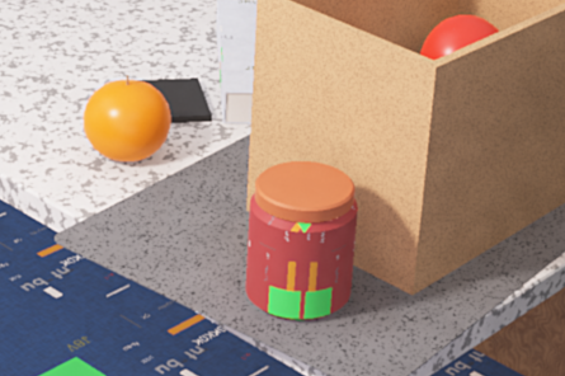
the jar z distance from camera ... 133 cm.
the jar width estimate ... 9 cm.
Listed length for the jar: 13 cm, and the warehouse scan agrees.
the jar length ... 13 cm.
